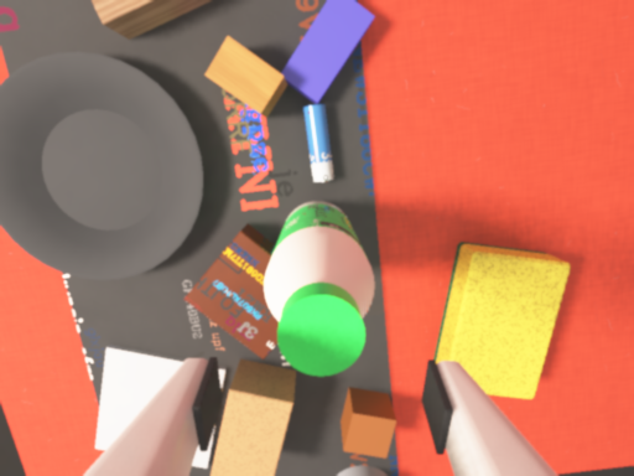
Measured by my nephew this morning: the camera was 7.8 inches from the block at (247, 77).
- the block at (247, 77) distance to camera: 7.8 inches
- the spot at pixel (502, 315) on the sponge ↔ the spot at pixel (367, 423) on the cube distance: 4.1 inches
